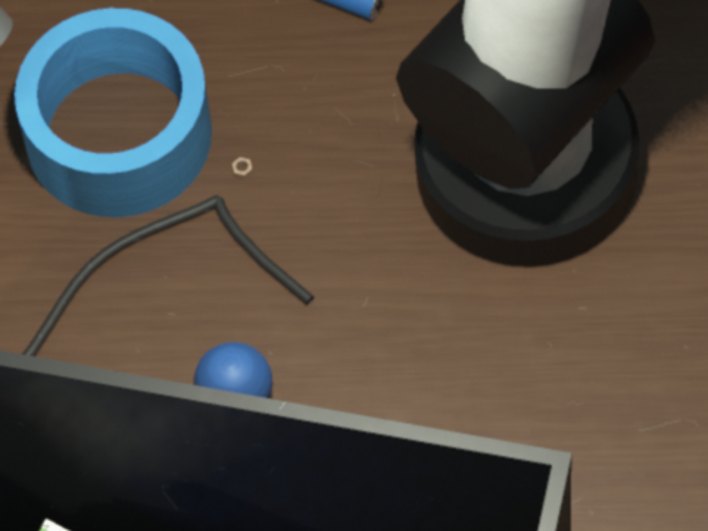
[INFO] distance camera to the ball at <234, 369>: 1.87 m
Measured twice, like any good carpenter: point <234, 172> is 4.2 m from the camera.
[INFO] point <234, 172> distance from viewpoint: 4.2 m
